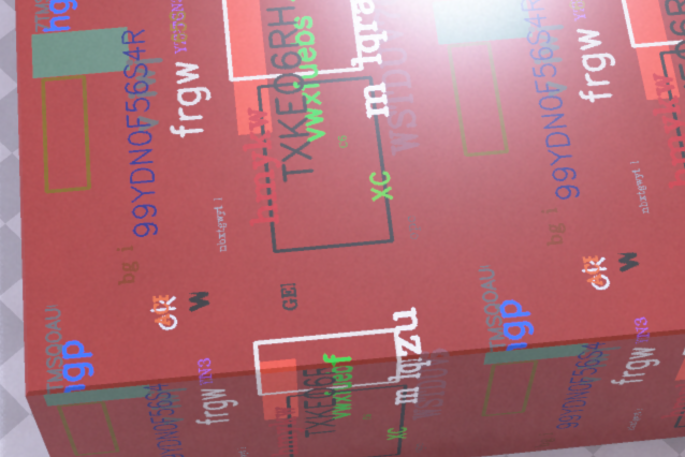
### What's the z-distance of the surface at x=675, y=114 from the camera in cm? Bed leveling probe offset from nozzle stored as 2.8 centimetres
40.6

